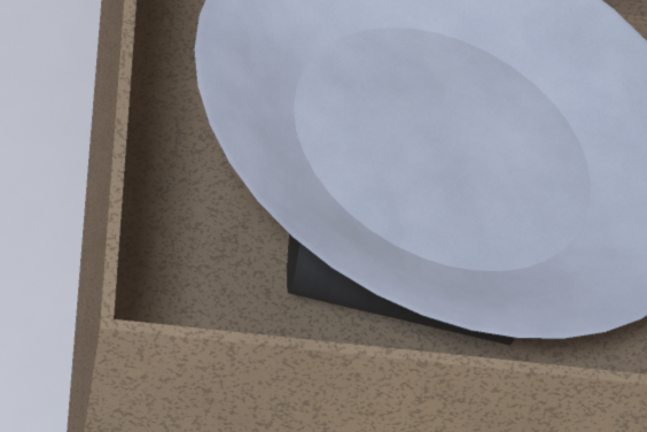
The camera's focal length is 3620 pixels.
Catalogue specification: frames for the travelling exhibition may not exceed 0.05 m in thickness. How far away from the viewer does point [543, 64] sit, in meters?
1.55 m.
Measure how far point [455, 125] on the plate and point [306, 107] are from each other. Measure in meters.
0.07 m.
